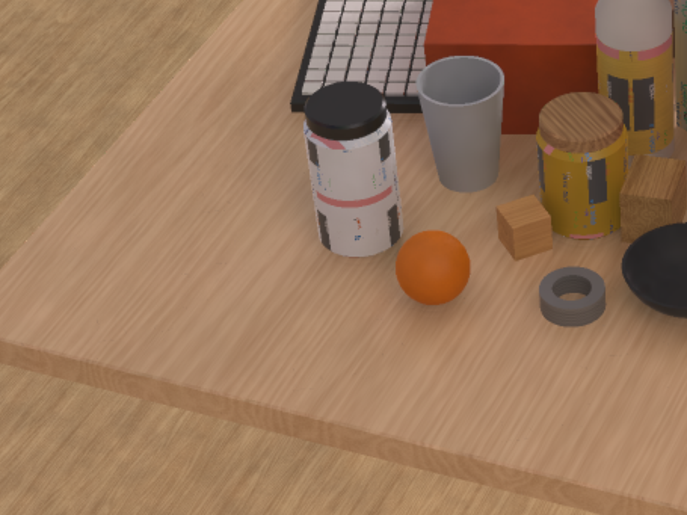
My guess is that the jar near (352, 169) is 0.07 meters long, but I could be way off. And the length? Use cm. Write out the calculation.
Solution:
Distance ≈ 191.2 cm
Edge pixels: (341, 81), (365, 255)
Span in pixels = √((365 - 341)² + (255 - 81)²) = 176 px
Focal length ≈ 2340 px
Real span = distance × span in pixels / focal length = 191.2 × 176 / 2340 = 14.4 cm
